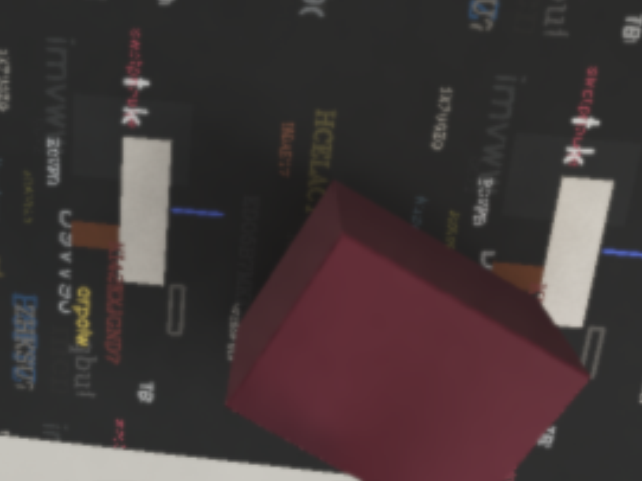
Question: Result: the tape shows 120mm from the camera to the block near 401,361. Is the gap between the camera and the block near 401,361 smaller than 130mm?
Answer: yes

